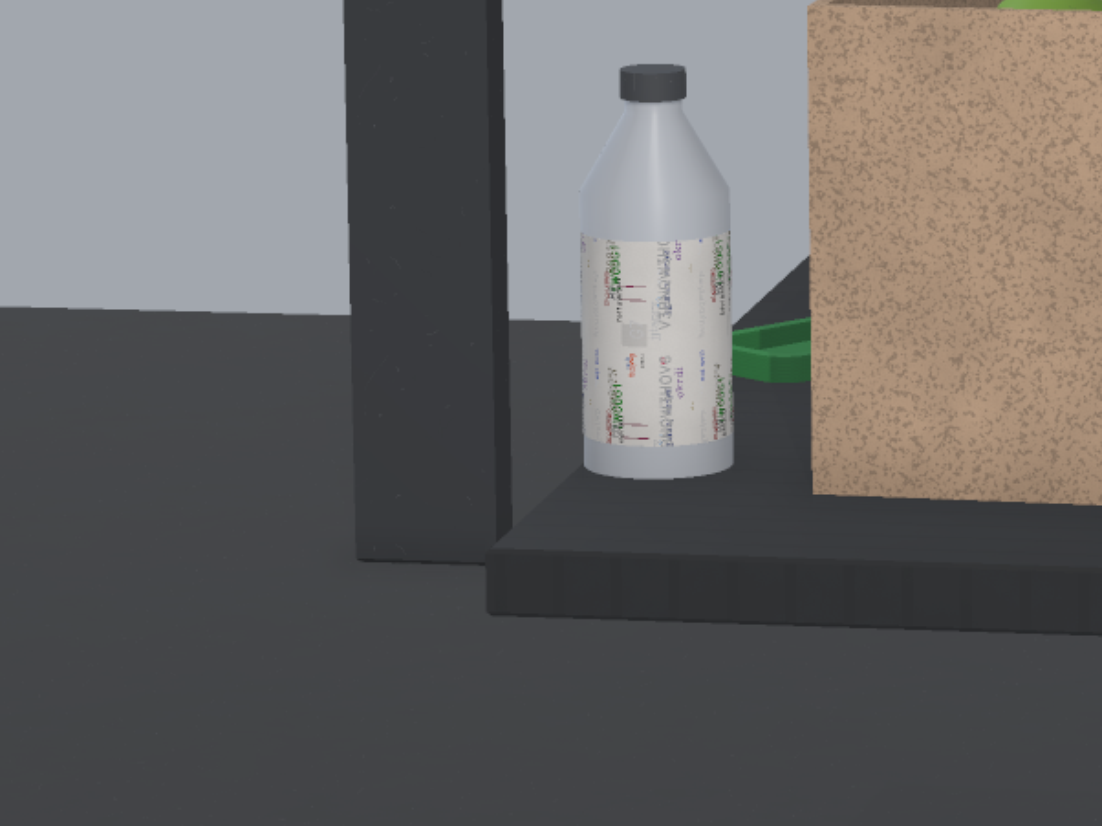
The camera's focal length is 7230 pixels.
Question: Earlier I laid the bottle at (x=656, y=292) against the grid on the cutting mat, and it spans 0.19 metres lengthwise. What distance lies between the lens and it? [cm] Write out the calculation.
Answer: Physical span ≈ 19.0 cm (given)
Endpoints: (652, 64), (658, 478)
Apparent span = √((658 − 652)² + (478 − 64)²) = 414 px
Depth = focal length × physical span / apparent span = 7230 × 19.0 / 414 = 331.8 cm
